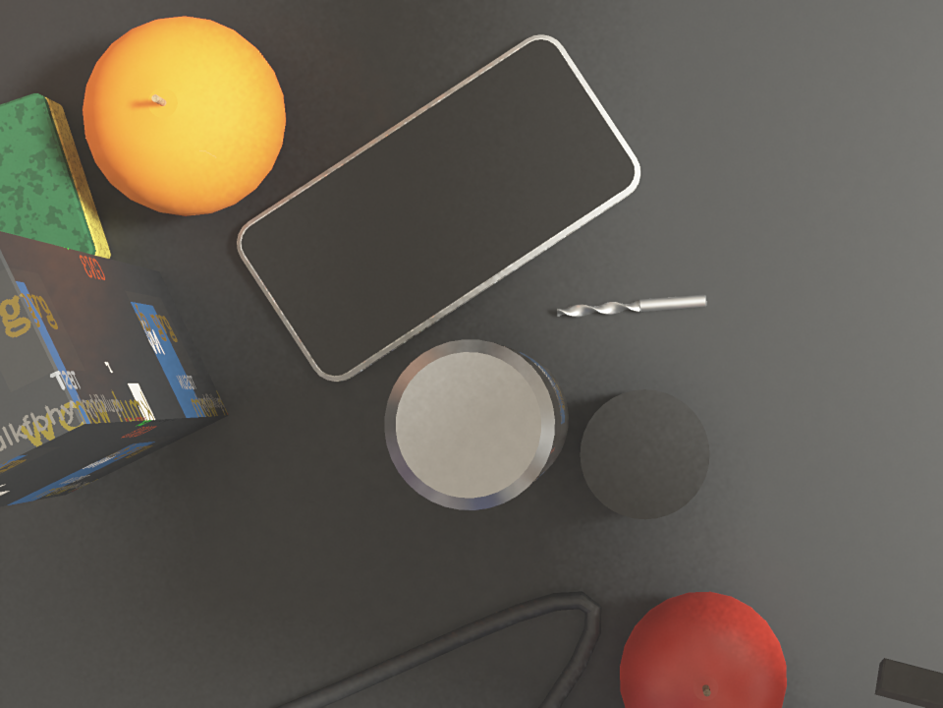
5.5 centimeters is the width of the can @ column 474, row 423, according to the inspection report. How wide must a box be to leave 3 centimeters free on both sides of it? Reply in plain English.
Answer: Going by the figure you gave, it's 11.5 centimeters.
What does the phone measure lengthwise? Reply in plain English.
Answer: It's 14.5 centimeters long.
